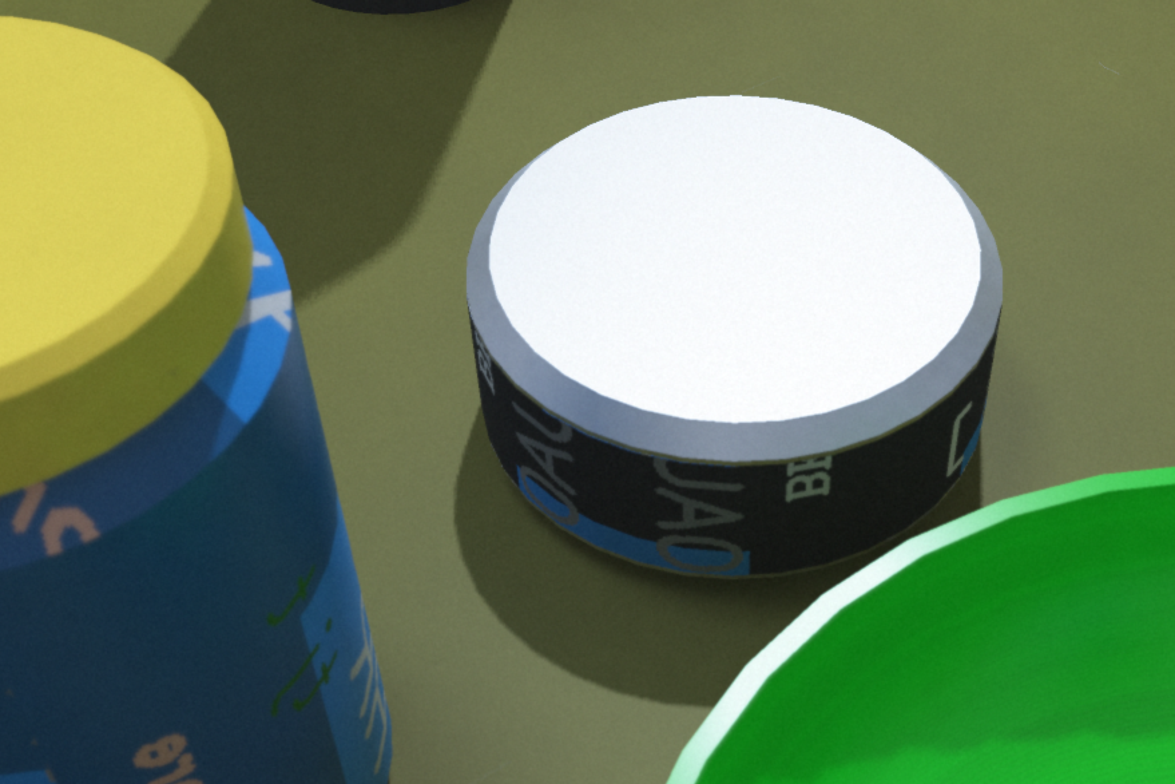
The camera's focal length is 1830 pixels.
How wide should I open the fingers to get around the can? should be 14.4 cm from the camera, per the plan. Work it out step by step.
Distance: about 27.9 cm
Edge pixels: (472, 337), (996, 337)
Size in pixels = 996 - 472 = 524 px
True size = distance * size in pixels / focal length = 27.9 * 524 / 1830 = 8.0 cm
